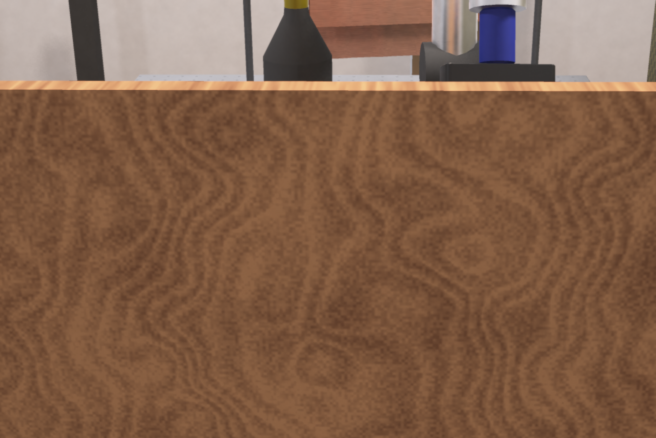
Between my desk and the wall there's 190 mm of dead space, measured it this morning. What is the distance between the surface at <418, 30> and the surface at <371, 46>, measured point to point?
Measured point to point, the surface at <418, 30> and the surface at <371, 46> are 85 mm apart.

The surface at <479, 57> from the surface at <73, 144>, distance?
A straight line from the surface at <479, 57> to the surface at <73, 144> would be 633 mm long.

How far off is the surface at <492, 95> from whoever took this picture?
The camera is separated from the surface at <492, 95> by 599 mm.

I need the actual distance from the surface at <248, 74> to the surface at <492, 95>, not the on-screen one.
Measured in 3D, the distance from the surface at <248, 74> to the surface at <492, 95> is 1166 mm.

